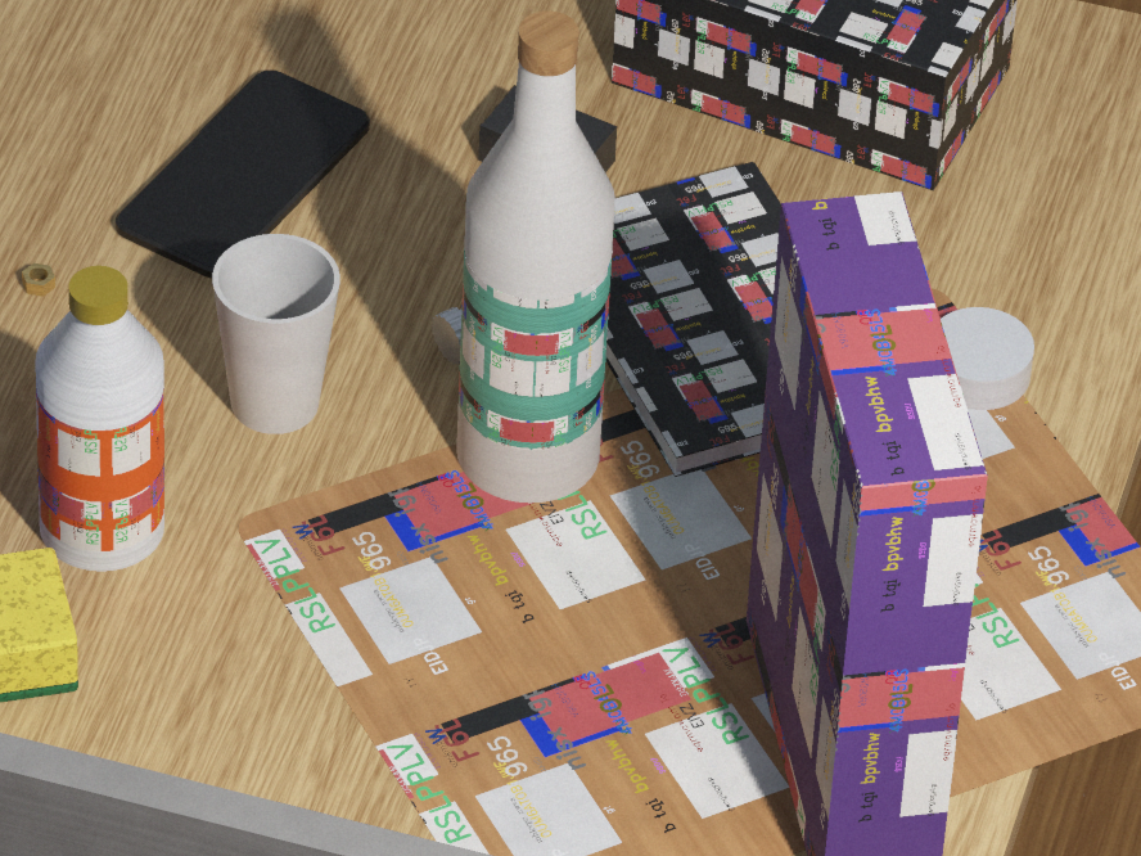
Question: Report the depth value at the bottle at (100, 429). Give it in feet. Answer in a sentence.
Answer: That's 11.4 feet.

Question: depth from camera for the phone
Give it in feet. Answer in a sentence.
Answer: It's about 12.3 feet away.

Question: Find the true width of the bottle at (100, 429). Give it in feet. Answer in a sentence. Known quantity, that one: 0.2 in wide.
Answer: Roughly 0.2 feet. The 0.2 in figure must have the wrong number or unit.

